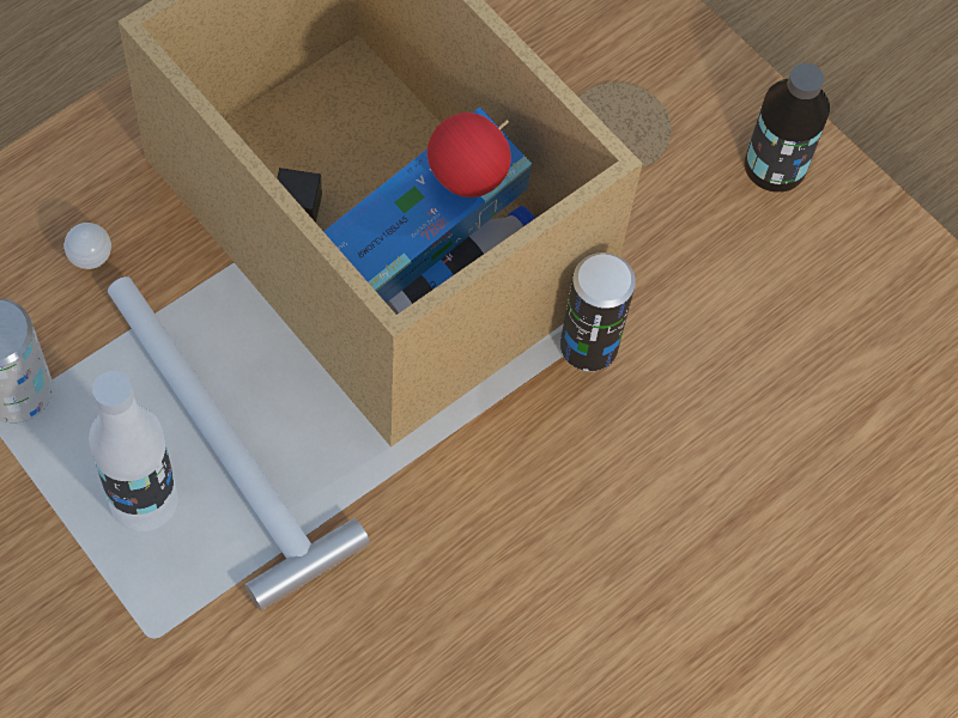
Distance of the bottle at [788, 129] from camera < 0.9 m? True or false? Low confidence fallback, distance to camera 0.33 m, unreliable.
false
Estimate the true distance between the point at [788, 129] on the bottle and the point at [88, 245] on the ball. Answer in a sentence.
The segment joining the point at [788, 129] on the bottle and the point at [88, 245] on the ball has a length of 0.64 m.
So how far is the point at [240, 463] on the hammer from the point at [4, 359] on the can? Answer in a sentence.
The vector from the point at [240, 463] on the hammer to the point at [4, 359] on the can has a length of 0.22 m.
